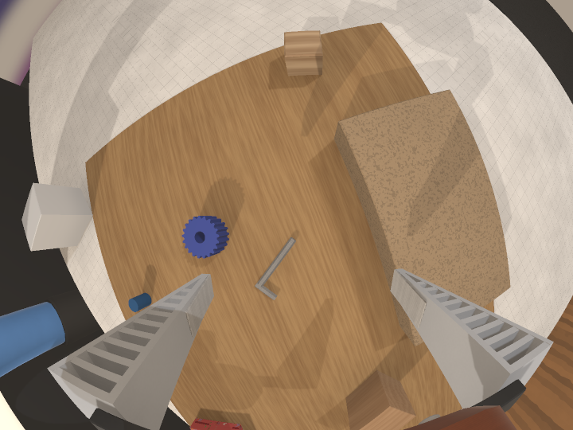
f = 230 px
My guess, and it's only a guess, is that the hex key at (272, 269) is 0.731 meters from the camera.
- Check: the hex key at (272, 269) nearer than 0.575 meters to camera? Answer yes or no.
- yes
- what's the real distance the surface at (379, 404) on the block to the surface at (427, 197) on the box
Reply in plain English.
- Roughly 0.178 meters in a straight line.
